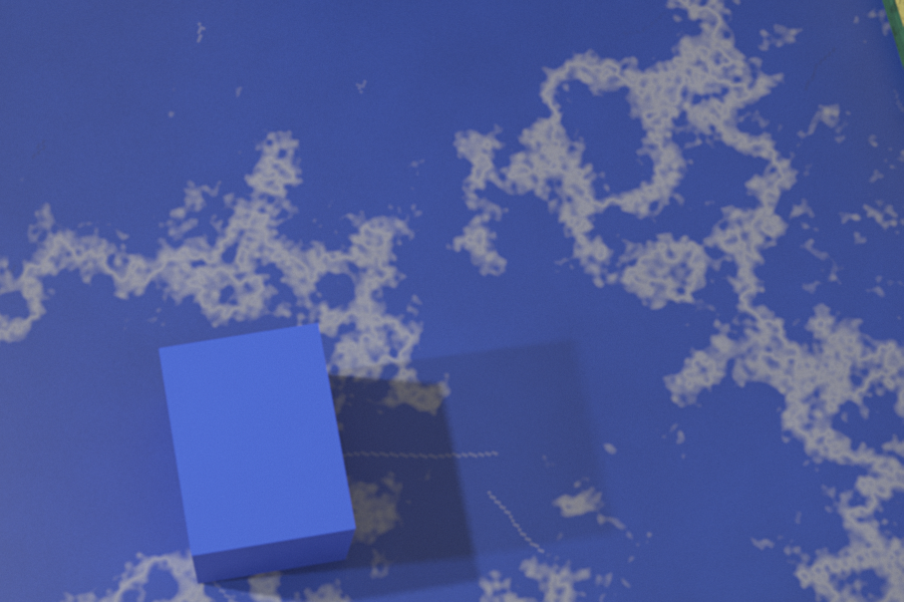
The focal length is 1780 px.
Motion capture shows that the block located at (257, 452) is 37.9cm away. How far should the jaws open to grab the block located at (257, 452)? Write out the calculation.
Depth = 37.9 cm (given)
Opposite edges: (177, 466), (338, 439)
Apparent size = sqrt((338 - 177)^2 + (466 - 439)^2) = 163 px
Physical size = depth * apparent size / focal length = 37.9 * 163 / 1780 = 3.5 cm
